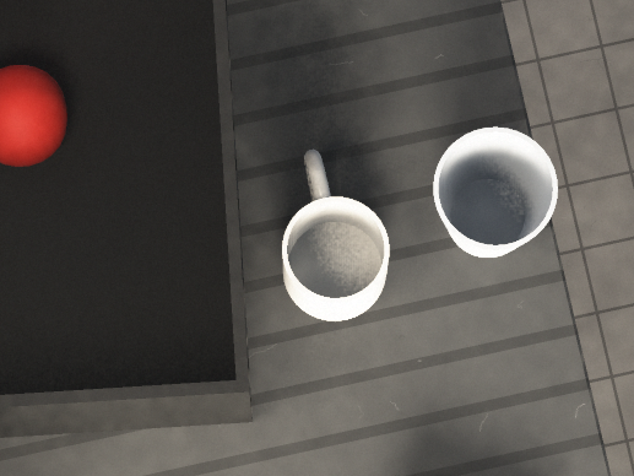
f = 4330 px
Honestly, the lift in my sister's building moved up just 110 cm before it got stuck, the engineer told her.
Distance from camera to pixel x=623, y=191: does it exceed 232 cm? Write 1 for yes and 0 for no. 1
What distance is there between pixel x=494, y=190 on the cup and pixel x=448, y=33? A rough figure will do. 10 cm.
